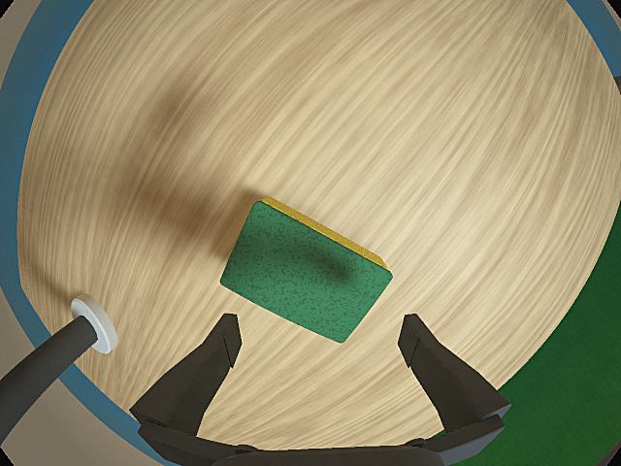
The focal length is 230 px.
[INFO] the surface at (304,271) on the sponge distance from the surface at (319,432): 26.6 cm
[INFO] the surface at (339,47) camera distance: 13.7 cm
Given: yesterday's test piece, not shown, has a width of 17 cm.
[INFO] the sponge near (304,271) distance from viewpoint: 14.3 cm
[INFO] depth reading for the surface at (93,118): 15.4 cm
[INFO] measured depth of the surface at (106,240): 18.5 cm
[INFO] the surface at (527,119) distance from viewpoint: 13.5 cm
